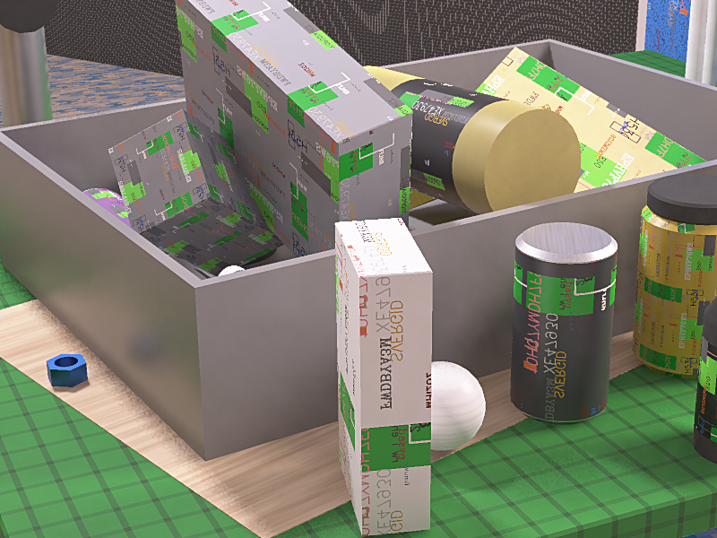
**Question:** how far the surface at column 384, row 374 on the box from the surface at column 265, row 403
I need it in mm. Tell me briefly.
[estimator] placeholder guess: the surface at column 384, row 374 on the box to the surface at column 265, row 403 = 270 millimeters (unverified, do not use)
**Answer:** My estimate is 152 millimeters.

